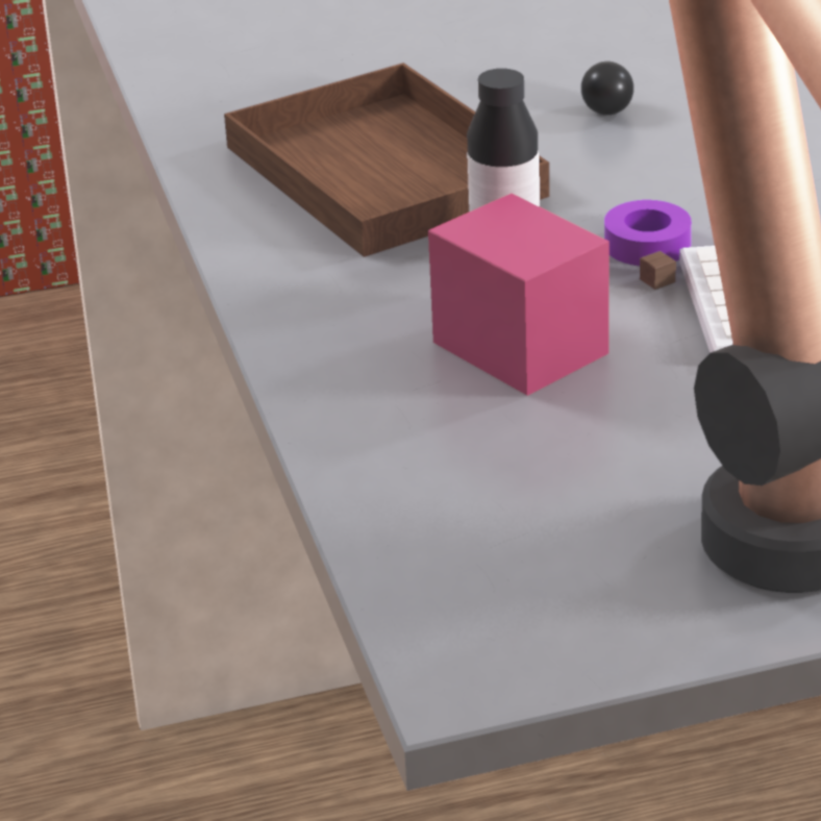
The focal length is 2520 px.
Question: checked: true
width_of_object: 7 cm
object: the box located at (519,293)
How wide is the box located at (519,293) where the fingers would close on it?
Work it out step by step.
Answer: True size ≈ 7.0 cm (as stated)
No estimate is needed, so the answer is 7.0 cm.
